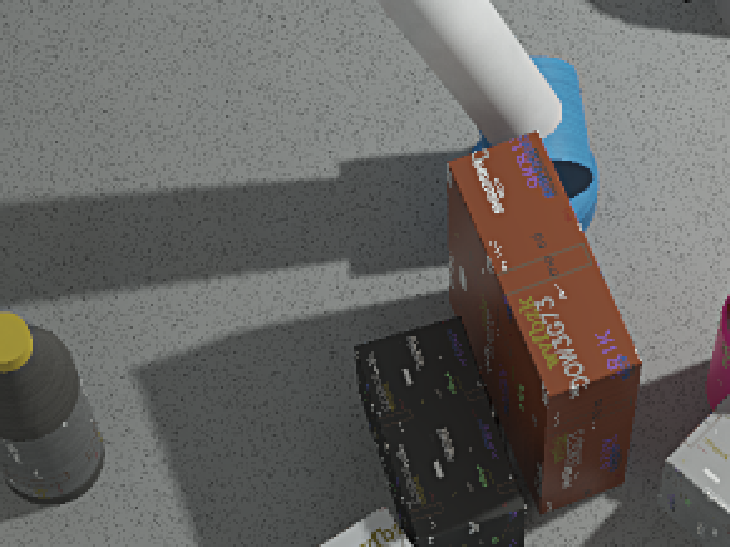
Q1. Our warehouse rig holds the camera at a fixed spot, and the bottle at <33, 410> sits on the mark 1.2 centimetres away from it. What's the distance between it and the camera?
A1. It looks closer to 147 centimetres, so I'd double-check that 1.2 centimetres.

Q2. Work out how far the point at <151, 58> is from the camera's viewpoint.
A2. 171 centimetres.

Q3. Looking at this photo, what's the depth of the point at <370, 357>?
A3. 154 centimetres.

